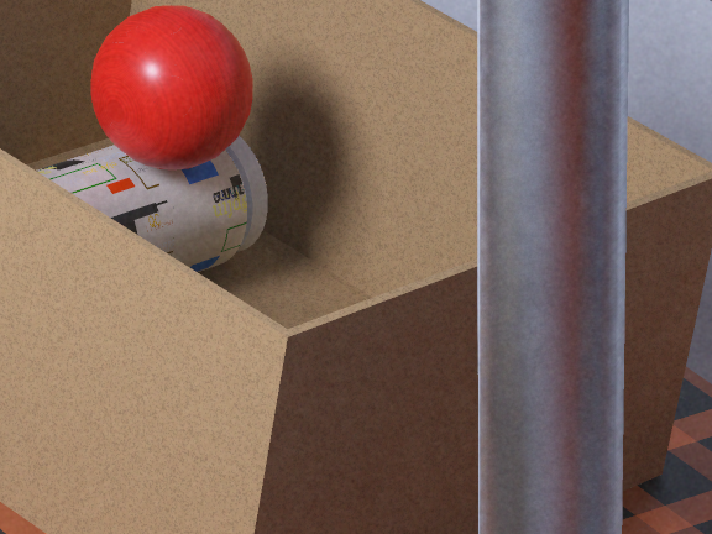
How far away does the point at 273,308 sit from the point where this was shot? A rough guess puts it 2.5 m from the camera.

2.36 m

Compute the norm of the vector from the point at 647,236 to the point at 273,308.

0.26 m

